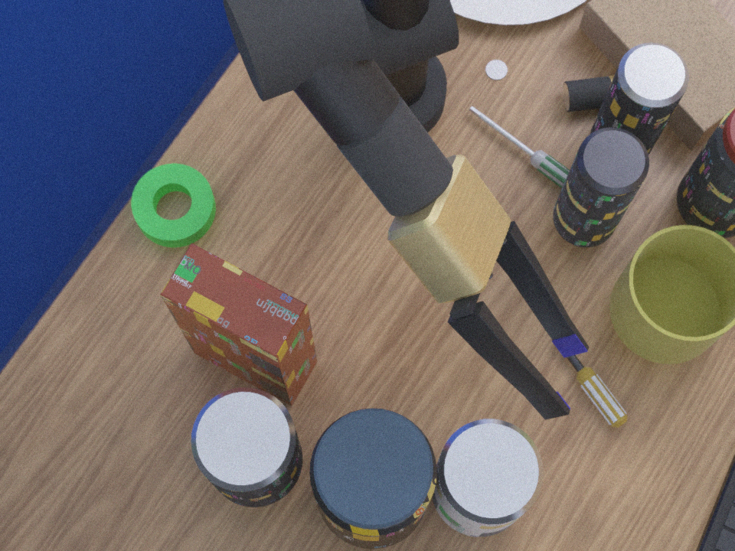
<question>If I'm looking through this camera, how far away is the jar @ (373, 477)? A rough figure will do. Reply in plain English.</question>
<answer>It's about 85 centimeters away.</answer>
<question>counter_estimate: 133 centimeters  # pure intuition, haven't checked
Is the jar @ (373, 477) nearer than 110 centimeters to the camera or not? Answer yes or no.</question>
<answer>Yes</answer>
